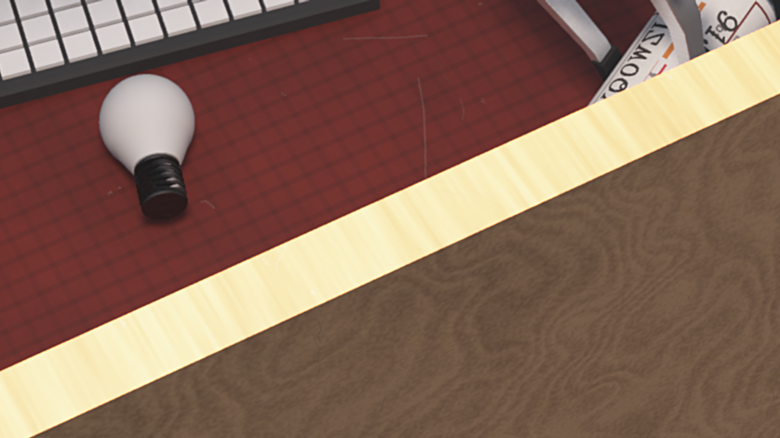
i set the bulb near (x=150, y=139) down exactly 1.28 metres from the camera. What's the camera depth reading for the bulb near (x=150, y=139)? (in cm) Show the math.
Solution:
Distance from the camera = 128.0 cm (from the question)
There's nothing to calculate: the depth is 128.0 cm.
